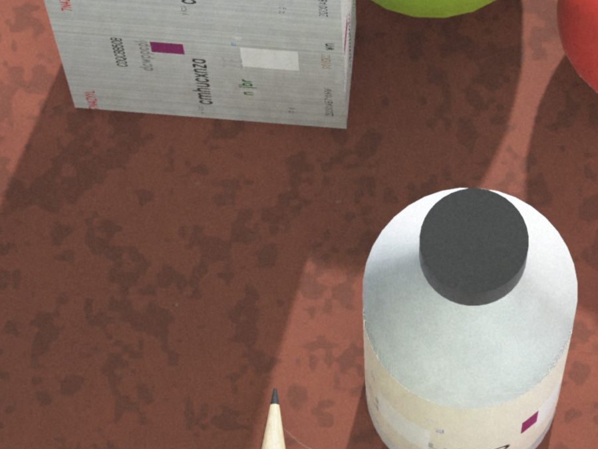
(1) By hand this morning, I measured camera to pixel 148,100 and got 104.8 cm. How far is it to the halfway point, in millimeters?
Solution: 524
